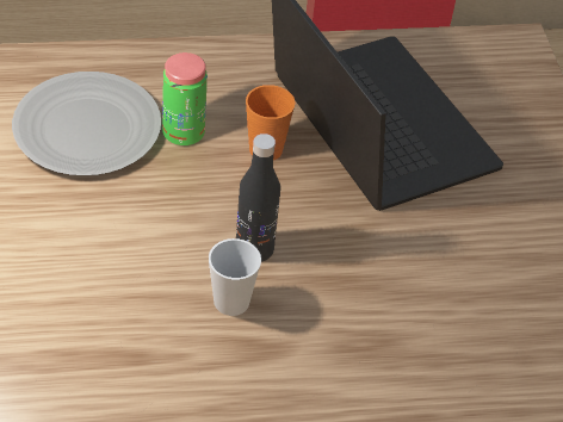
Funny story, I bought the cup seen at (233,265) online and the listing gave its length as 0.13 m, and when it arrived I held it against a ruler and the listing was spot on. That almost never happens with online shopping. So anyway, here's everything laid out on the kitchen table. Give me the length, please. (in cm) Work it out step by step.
True size ≈ 13.0 cm (given)
Answer: 13.0 cm
